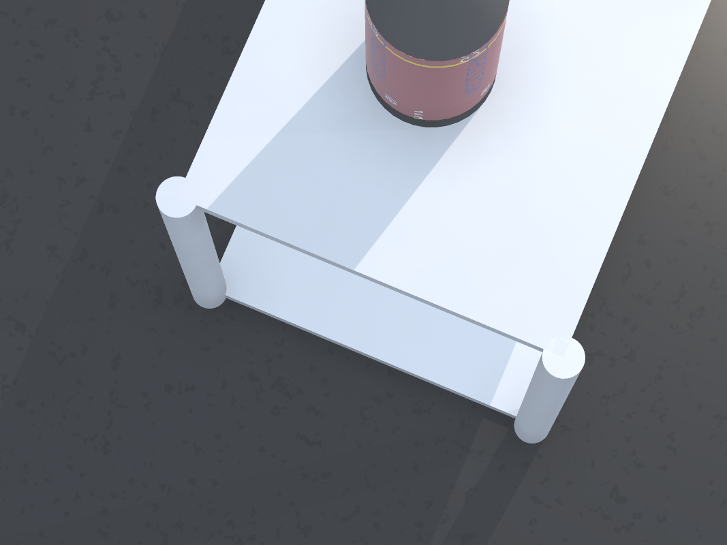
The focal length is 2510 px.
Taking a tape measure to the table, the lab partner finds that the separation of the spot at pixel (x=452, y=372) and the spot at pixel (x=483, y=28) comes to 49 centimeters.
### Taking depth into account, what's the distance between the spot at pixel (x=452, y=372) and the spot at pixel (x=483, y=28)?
49 centimeters

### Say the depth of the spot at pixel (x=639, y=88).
154.8 centimeters

